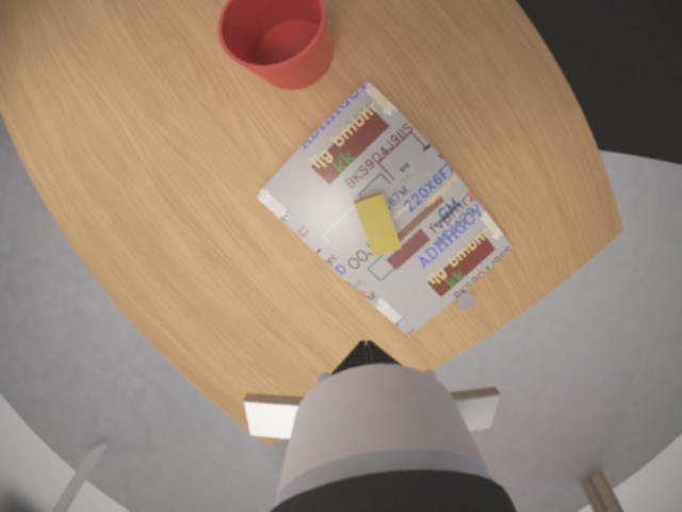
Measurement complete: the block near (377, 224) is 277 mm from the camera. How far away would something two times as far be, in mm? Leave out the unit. 554
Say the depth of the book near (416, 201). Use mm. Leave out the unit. 283
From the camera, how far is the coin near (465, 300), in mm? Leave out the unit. 330
